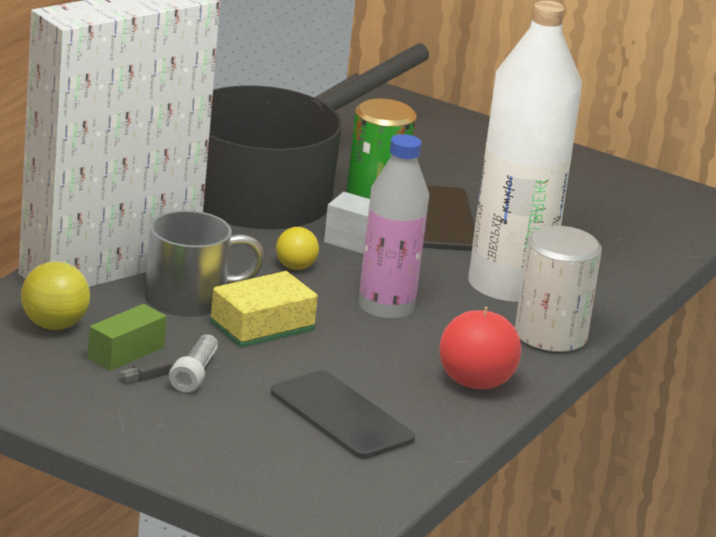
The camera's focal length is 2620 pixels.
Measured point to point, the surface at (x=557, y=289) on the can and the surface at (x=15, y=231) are 0.85m apart.
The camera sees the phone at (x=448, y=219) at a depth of 2.86m.
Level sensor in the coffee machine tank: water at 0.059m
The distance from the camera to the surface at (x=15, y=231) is 3.17m.
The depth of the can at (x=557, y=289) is 2.59m.
